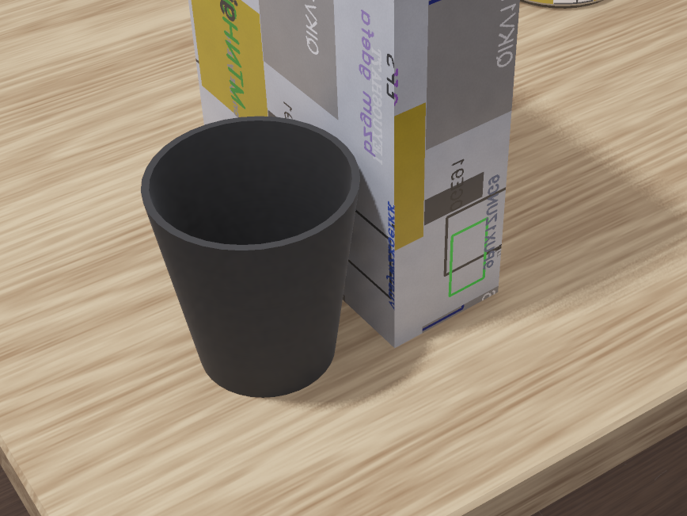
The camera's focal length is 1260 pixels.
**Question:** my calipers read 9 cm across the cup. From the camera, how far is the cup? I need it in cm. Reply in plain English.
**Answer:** 58 cm.

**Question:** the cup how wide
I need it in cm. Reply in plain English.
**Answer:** 9 cm

